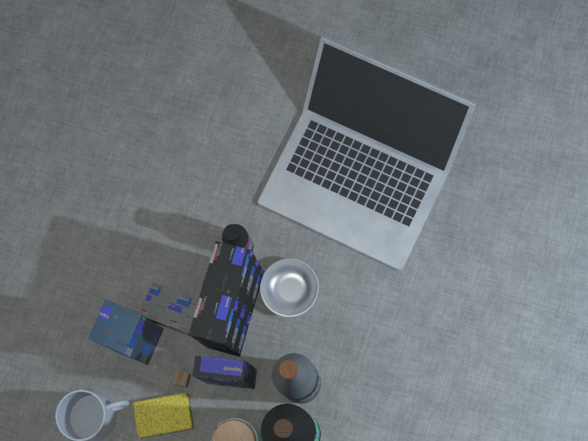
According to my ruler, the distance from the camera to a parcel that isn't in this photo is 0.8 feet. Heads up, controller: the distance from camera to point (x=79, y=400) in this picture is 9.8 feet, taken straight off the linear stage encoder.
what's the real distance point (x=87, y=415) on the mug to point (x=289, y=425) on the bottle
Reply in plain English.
Straight line: 2.2 feet.
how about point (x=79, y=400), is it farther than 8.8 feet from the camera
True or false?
true
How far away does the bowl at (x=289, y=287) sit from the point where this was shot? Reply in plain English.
The depth is 9.9 feet.
